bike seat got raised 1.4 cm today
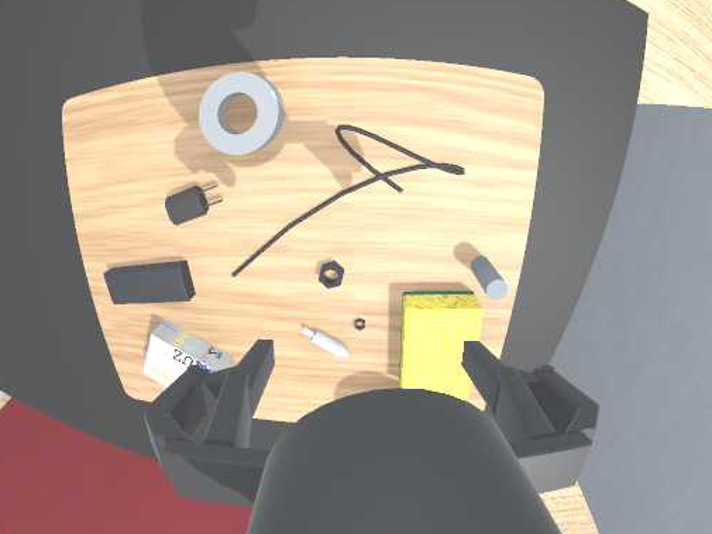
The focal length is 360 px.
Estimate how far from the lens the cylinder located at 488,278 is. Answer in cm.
Approx. 26 cm.

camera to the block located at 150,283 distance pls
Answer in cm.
Approx. 30.2 cm.

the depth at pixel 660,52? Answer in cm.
Approx. 76.8 cm.

